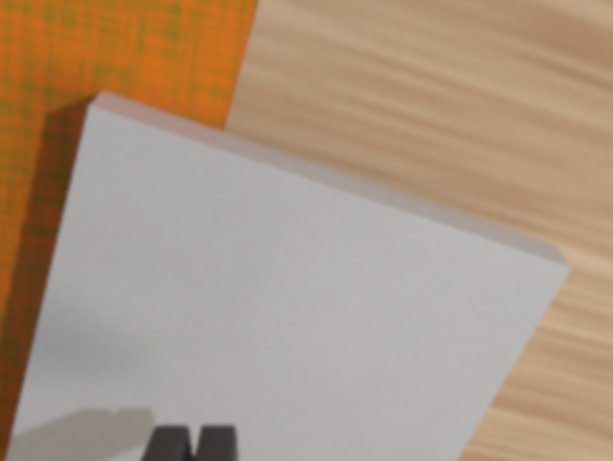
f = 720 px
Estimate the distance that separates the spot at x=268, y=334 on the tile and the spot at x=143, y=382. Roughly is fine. 3 centimeters.
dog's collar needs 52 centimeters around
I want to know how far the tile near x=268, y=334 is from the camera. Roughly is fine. 16 centimeters.
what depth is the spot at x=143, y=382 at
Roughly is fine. 17 centimeters.
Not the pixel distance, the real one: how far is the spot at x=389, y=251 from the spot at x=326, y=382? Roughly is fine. 4 centimeters.
